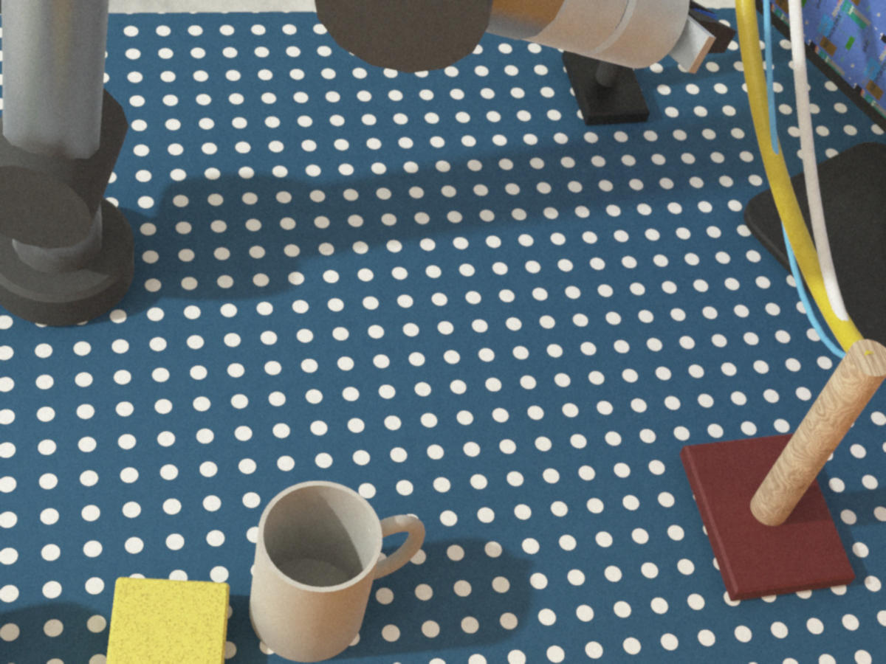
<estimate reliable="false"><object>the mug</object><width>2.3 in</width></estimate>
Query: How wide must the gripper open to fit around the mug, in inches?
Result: about 3.2 in
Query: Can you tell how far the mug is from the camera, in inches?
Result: about 38.1 in
